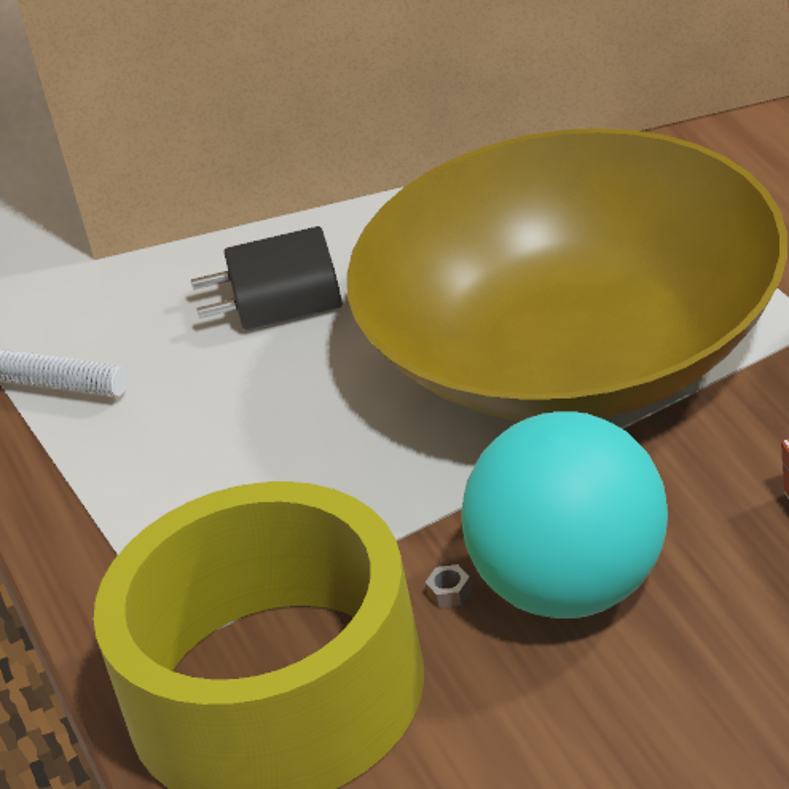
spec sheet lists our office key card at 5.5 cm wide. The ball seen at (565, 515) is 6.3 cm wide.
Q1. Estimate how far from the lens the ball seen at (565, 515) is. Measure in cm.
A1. 69.5 cm

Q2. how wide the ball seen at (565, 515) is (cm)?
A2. 6.3 cm

